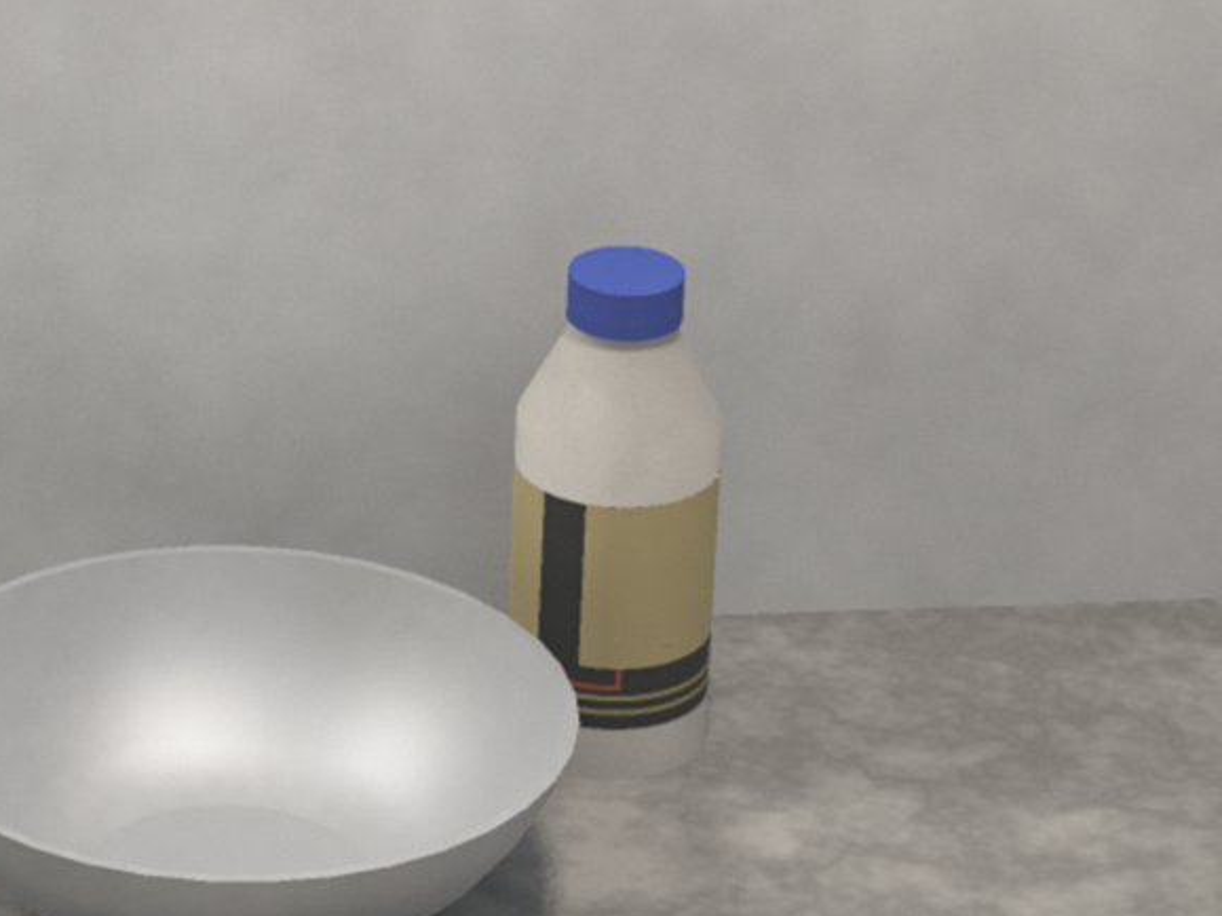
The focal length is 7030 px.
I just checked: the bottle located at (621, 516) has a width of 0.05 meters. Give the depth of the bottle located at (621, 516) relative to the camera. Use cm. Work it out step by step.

True span ≈ 5.0 cm (as stated)
Opposite edges: (513, 507), (716, 518)
Span in pixels = √((716 − 513)² + (518 − 507)²) = 203 px
Depth = focal length × true span / span in pixels = 7030 × 5.0 / 203 = 173.2 cm
